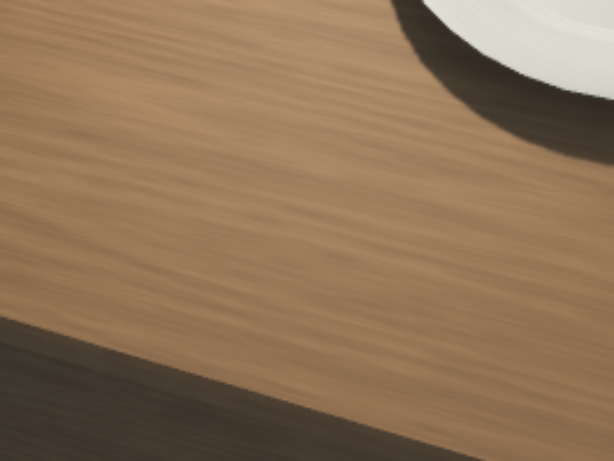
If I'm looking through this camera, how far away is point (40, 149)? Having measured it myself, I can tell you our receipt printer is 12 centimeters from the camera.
25.3 centimeters
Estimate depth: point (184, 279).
23.5 centimeters
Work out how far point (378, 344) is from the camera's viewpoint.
22.5 centimeters
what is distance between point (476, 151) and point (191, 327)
9.8 centimeters
